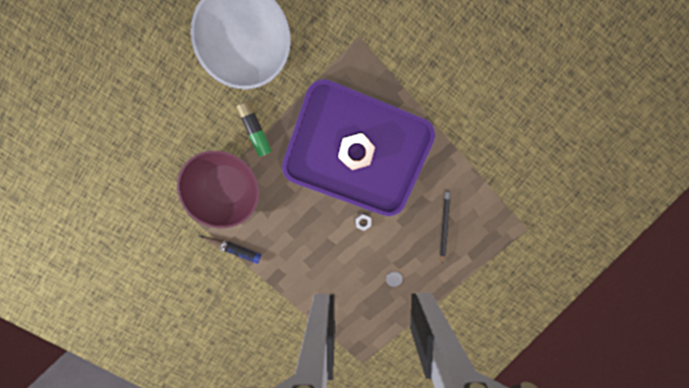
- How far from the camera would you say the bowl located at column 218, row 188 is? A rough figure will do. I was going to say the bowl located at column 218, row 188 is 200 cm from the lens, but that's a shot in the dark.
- 43 cm
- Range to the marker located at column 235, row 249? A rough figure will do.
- 44 cm
